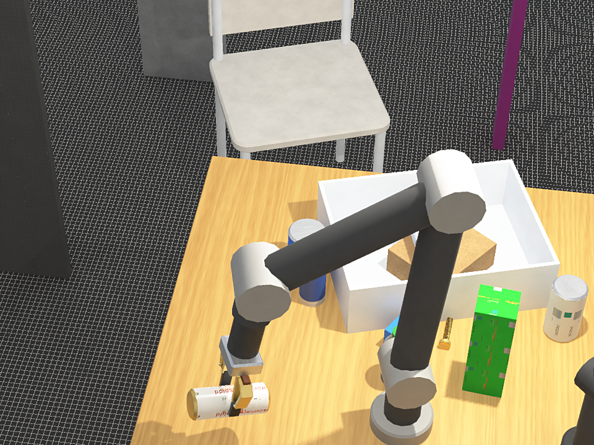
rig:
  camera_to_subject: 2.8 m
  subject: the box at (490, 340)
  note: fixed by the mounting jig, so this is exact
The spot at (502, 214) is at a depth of 3.36 m.
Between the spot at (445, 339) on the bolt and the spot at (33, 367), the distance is 1.87 m.
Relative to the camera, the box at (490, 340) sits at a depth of 2.8 m.
